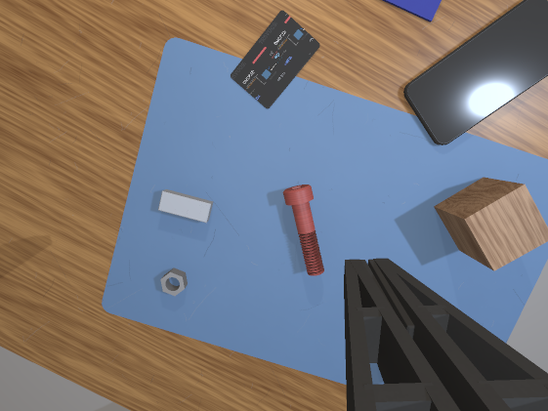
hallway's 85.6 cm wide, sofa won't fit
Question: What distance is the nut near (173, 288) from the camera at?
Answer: Roughly 38.3 cm

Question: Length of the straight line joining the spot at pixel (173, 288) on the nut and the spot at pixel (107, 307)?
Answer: Roughly 8.9 cm

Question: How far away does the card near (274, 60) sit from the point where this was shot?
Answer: Roughly 34 cm

